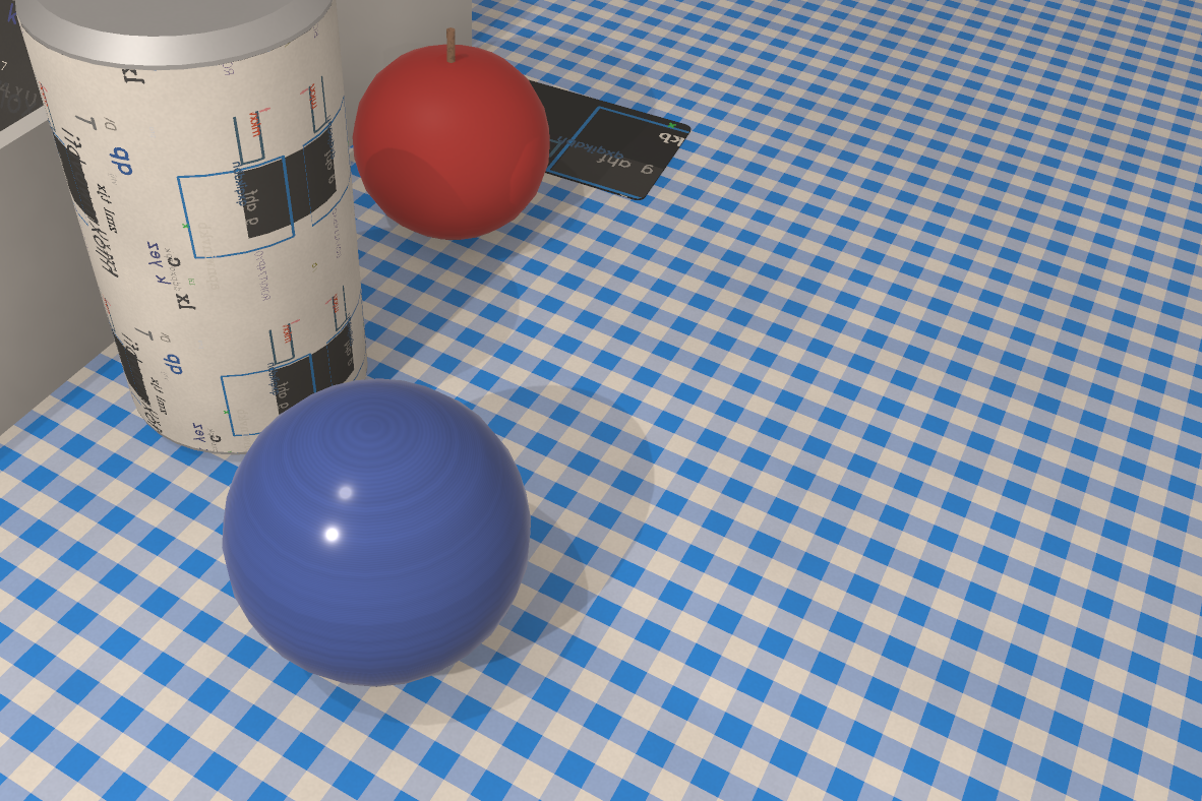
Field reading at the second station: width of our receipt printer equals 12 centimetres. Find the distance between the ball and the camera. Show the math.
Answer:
Actual span ≈ 6.3 cm
Edge pixels: (224, 518), (528, 546)
Apparent span = √((528 - 224)² + (546 - 518)²) = 305 px
Focal length ≈ 1140 px
Distance = focal length · actual span / apparent span = 1140 · 6.3 / 305 = 23.5 cm
